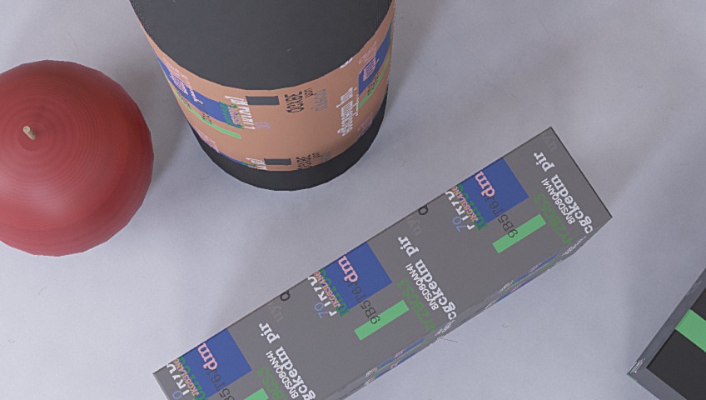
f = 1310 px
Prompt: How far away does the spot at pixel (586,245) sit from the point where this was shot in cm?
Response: 55.6 centimetres

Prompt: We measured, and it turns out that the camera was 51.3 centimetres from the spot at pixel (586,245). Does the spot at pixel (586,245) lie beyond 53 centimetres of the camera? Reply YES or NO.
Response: NO

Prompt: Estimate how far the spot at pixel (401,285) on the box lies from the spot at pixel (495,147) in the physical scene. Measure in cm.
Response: 11.1 centimetres

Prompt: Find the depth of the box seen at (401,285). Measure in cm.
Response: 43 centimetres

